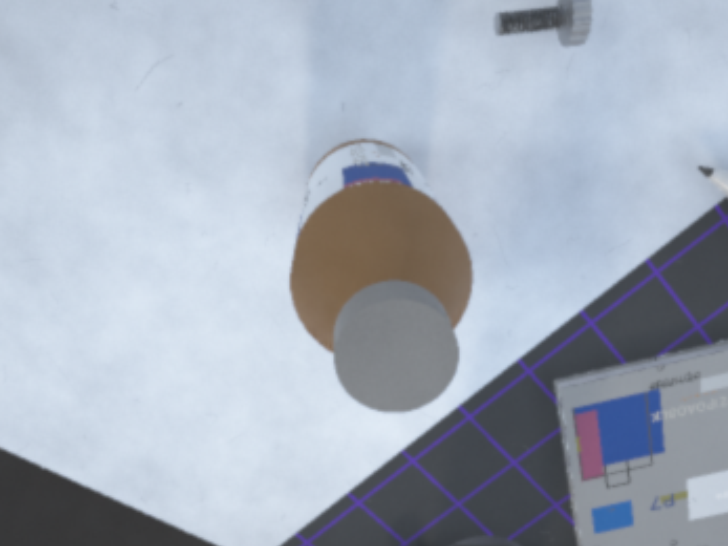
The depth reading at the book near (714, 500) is 15 inches.
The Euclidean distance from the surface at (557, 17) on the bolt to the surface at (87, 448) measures 13 inches.
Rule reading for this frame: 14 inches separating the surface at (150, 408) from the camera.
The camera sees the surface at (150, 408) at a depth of 14 inches.
